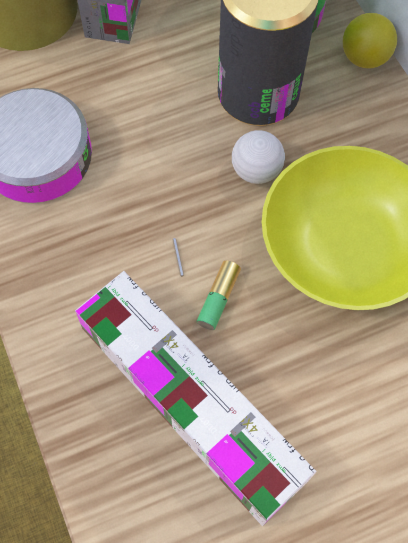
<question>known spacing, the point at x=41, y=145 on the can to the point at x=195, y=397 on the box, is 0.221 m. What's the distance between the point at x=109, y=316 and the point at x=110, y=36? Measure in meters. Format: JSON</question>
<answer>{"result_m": 0.259}</answer>
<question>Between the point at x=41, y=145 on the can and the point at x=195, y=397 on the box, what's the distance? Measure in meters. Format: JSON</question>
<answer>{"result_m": 0.221}</answer>
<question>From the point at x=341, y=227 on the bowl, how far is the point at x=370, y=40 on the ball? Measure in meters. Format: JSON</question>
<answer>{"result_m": 0.151}</answer>
